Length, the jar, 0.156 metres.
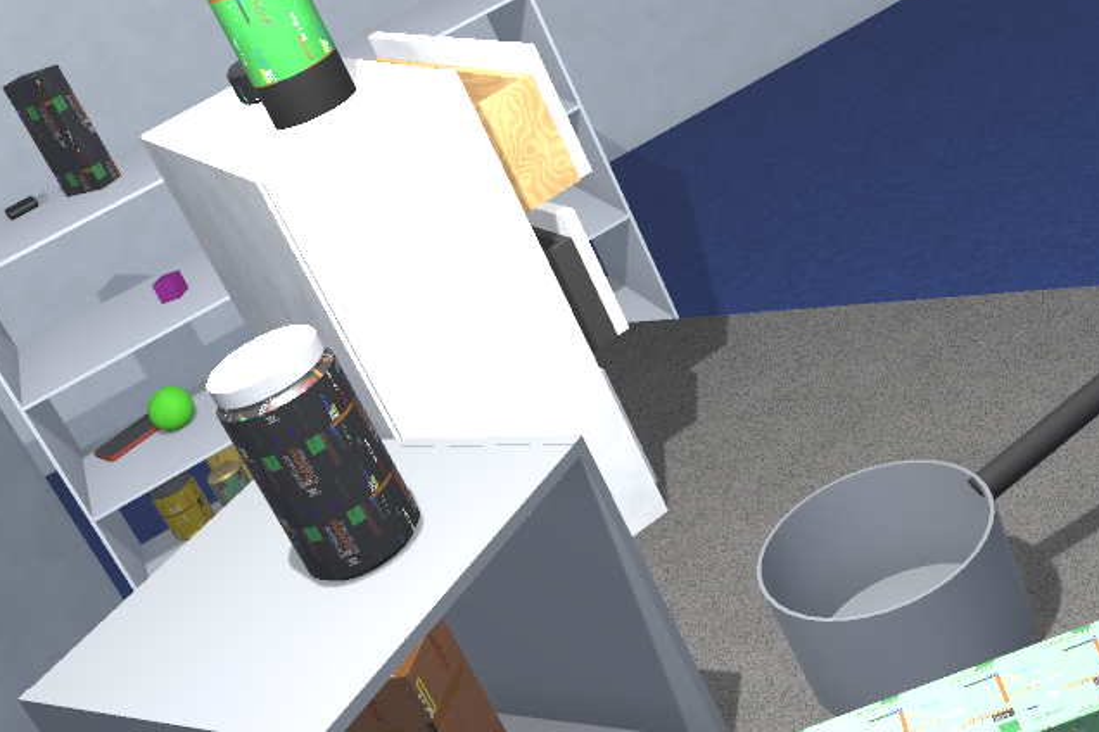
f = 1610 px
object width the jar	0.075 metres.
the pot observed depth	1.196 metres.
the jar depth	0.947 metres.
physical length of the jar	0.156 metres.
